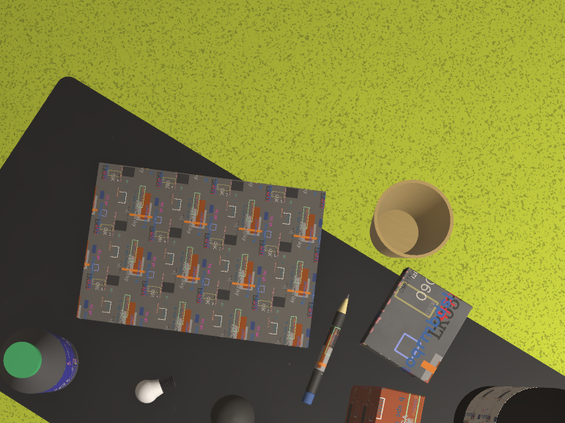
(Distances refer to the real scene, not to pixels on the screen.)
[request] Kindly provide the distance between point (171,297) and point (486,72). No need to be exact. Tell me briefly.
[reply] Between point (171,297) and point (486,72), the distance is 40 cm.
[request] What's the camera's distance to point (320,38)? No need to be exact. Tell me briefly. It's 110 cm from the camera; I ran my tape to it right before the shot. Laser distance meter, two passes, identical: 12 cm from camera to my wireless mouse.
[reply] The distance from the camera to point (320,38) is 110 cm.
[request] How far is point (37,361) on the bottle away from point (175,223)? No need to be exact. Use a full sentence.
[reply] The direct distance between point (37,361) on the bottle and point (175,223) works out to 23 cm.
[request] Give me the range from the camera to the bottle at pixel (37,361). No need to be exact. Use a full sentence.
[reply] The camera is separated from the bottle at pixel (37,361) by 86 cm.
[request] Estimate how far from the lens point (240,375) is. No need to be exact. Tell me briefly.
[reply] The camera is separated from point (240,375) by 104 cm.
